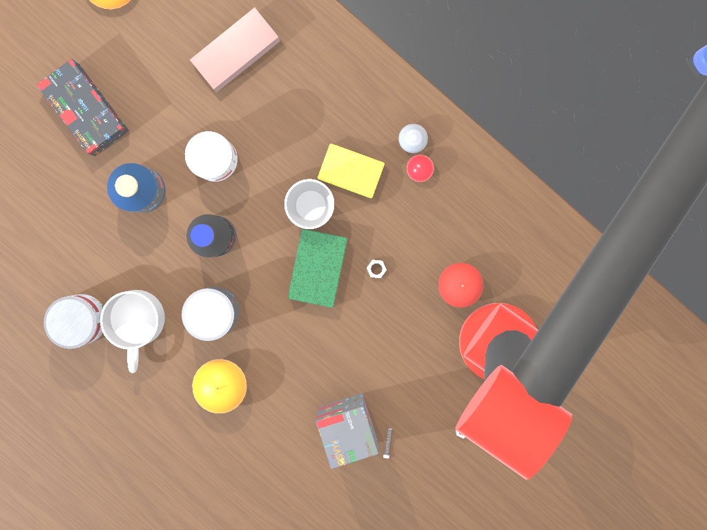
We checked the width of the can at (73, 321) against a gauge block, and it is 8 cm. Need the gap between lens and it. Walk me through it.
Physical size = 8.0 cm (as stated)
Endpoints: (44, 325), (99, 318)
Size in the image = √((99 − 44)² + (325 − 318)²) = 55 px
Focal length ≈ 1610 px
Distance = focal length × physical size / size in the image = 1610 × 8.0 / 55 = 234.2 cm
